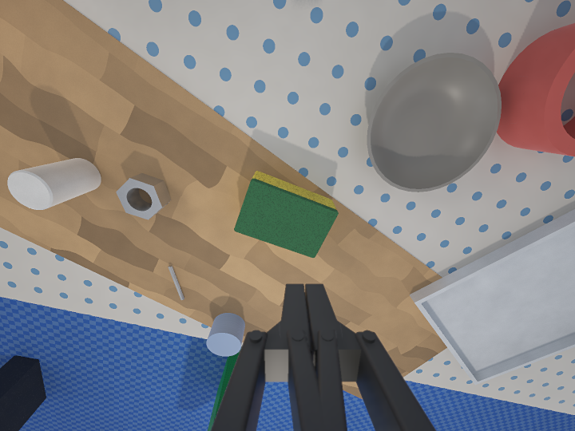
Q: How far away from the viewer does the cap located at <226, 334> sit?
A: 28.9 cm
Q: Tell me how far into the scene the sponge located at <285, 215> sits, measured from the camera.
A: 21.8 cm
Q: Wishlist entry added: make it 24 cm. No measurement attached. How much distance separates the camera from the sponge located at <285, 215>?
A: 21.8 cm
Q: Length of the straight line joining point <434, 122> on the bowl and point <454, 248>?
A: 15.3 cm
